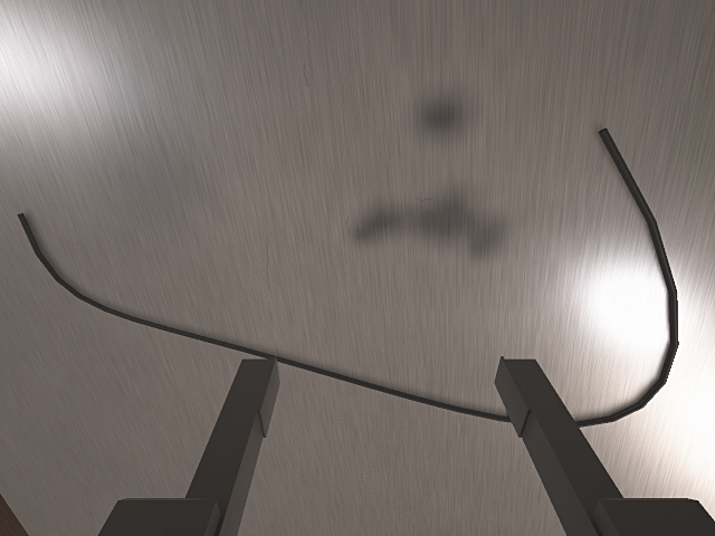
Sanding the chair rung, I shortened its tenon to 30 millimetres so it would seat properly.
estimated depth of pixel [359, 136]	157 millimetres.
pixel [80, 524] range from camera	353 millimetres.
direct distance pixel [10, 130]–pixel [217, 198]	126 millimetres.
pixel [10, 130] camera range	194 millimetres.
